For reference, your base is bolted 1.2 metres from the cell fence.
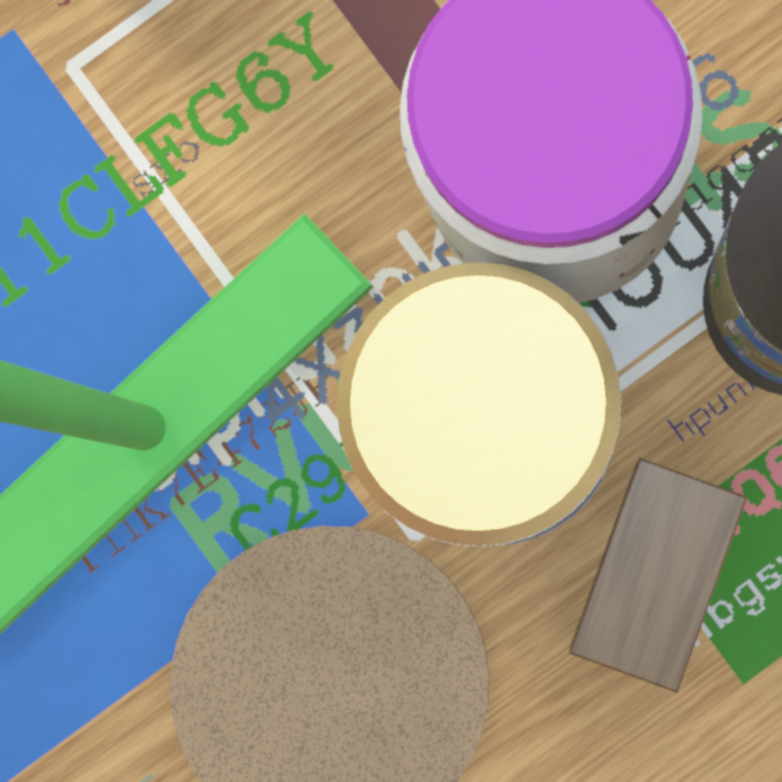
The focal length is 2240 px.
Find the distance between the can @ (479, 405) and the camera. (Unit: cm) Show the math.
True span ≈ 7.3 cm
Endpoints: (337, 404), (620, 404)
Apparent span = 620 − 337 = 283 px
Distance from the camera = focal length × true span / apparent span = 2240 × 7.3 / 283 = 57.8 cm
